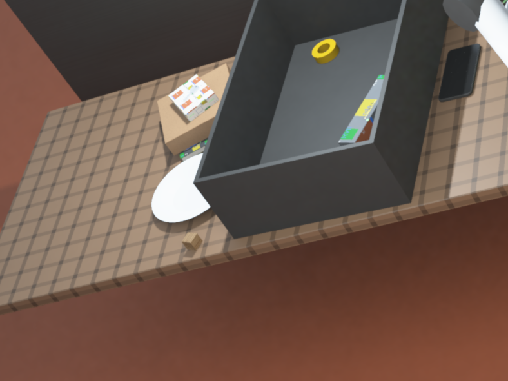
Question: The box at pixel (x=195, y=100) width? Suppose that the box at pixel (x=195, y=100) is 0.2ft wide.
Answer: 0.2ft

